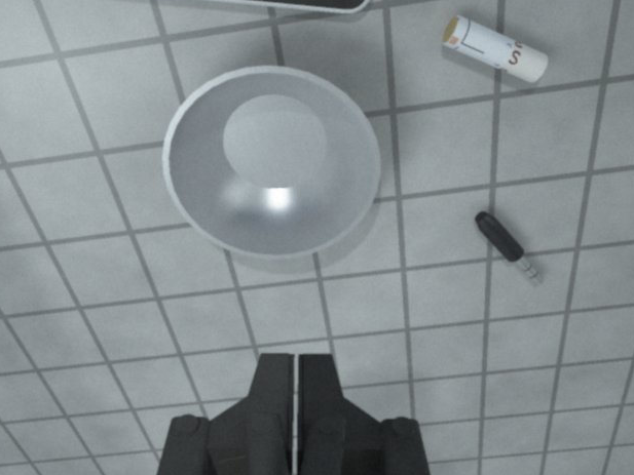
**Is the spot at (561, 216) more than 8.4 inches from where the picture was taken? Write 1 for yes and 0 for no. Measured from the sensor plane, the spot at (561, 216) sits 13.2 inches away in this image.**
1

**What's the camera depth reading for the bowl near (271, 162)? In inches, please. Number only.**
12.1

